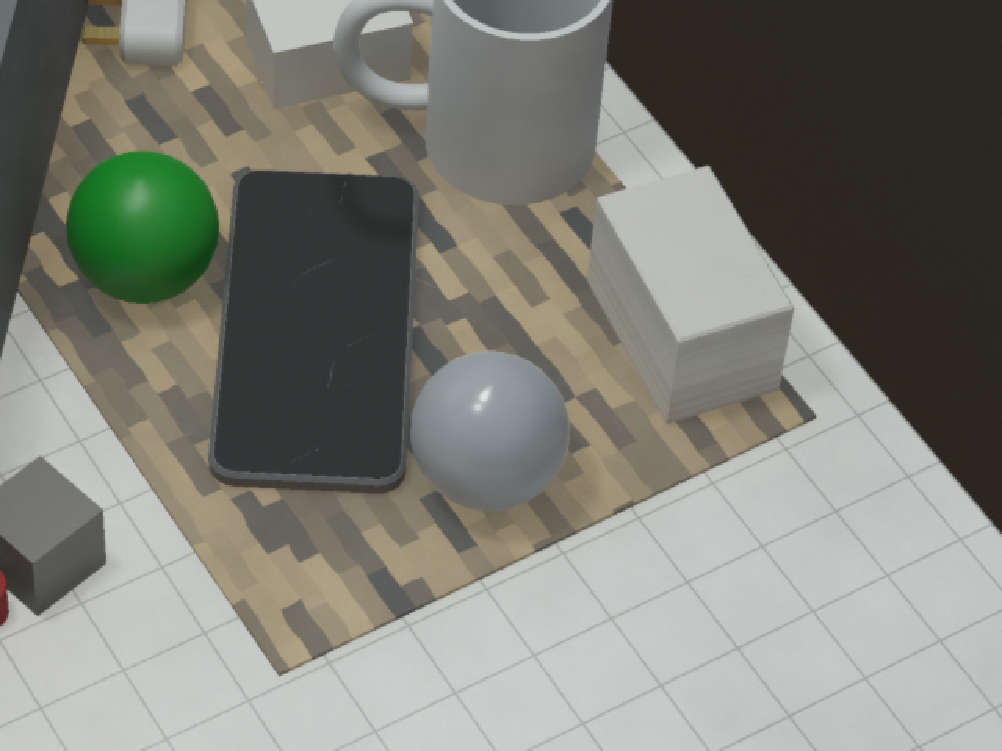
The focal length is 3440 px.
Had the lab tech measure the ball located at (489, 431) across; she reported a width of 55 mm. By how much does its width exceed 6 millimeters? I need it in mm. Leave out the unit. 49
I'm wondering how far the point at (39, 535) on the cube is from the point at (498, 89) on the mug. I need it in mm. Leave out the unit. 243
